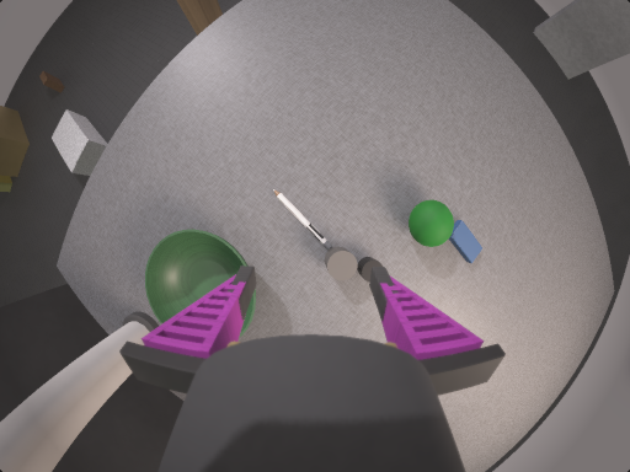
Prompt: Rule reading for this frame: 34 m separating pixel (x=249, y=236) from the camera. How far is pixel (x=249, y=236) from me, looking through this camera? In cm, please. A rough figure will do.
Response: That 34 m doesn't fit this picture. I'd estimate 34 cm.

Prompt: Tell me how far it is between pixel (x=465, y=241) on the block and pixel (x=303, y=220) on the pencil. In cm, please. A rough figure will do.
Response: 26 cm.

